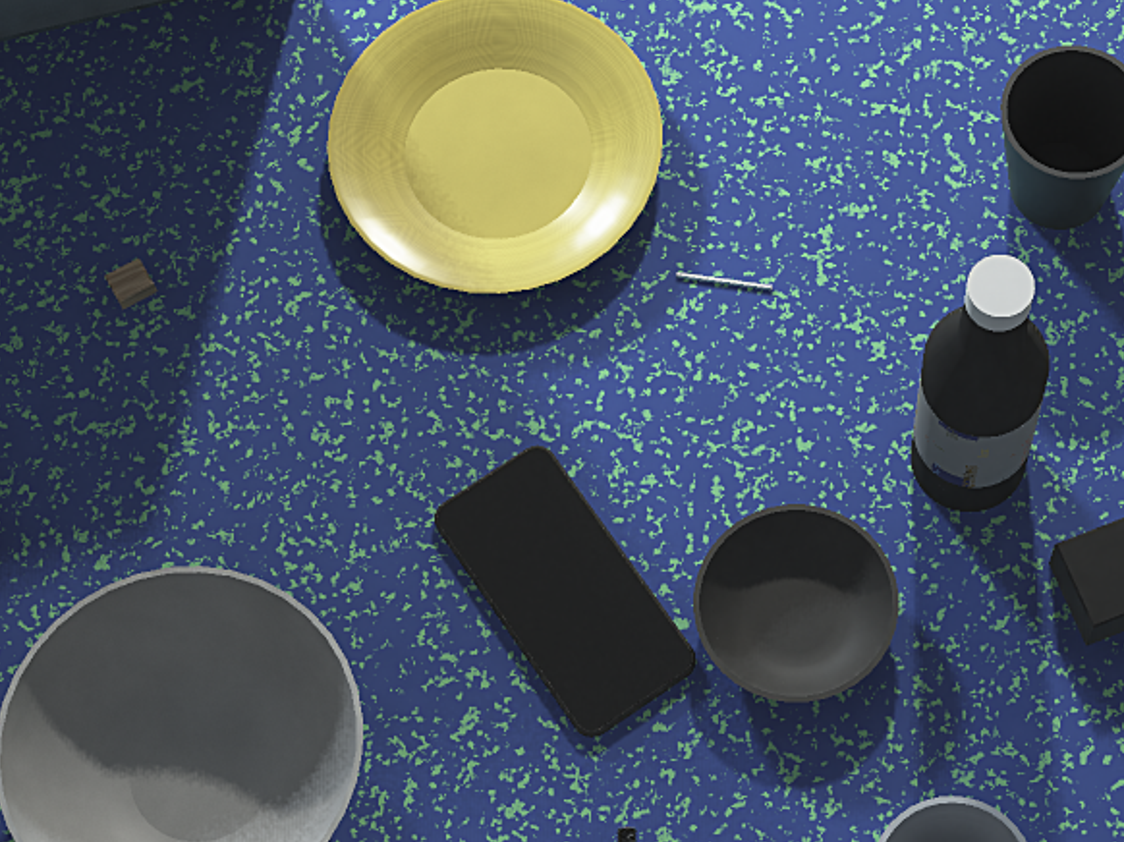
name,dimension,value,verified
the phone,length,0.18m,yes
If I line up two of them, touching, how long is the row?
Going by the figure you gave, it's 0.36m.
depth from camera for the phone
The camera is 1.84m from the phone.
